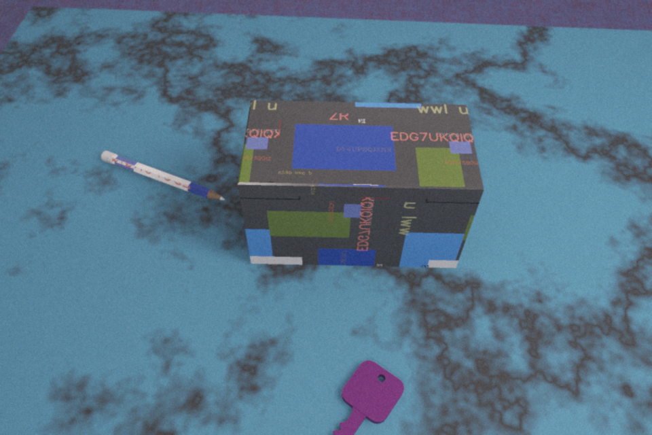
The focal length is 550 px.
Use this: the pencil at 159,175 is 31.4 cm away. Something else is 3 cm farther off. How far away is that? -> That comes to 34.4 cm.
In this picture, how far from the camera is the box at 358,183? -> The depth is 23.6 cm.
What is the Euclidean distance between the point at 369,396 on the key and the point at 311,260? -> 7.4 cm
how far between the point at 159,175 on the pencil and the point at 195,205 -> I get 2.8 cm.
